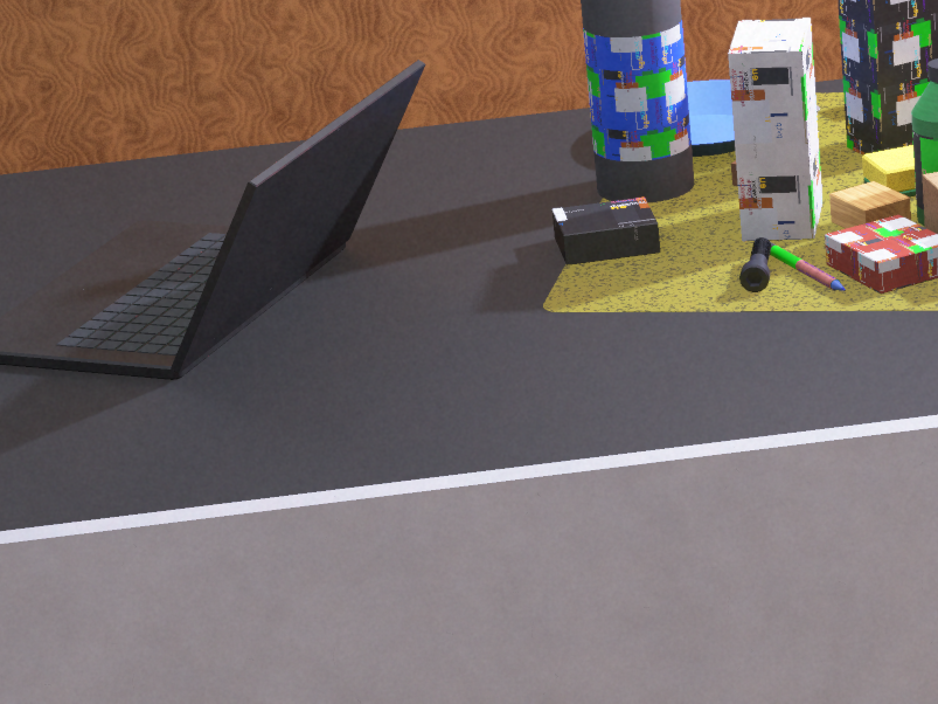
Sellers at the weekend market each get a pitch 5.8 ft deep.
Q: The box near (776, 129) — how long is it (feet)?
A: Roughly 0.6 ft.
